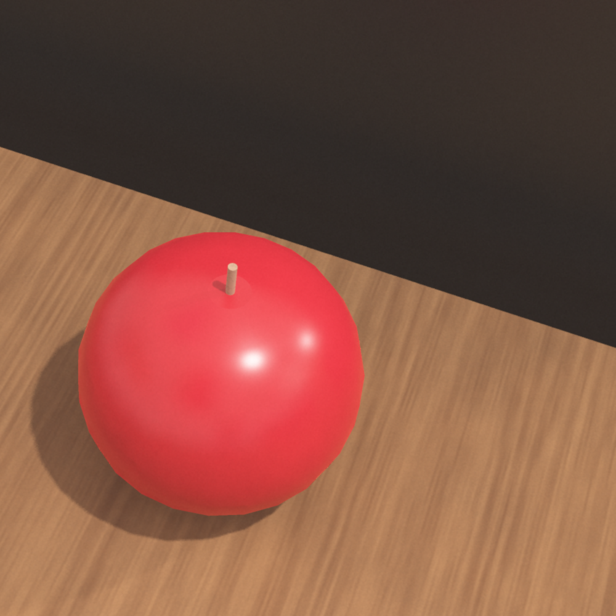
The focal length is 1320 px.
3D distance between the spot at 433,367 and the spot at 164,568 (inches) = 4.5
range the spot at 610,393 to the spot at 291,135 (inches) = 5.7
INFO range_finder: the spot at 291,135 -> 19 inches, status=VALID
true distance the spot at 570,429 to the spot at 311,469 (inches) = 4.2
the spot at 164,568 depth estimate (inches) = 15.1
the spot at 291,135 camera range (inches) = 19
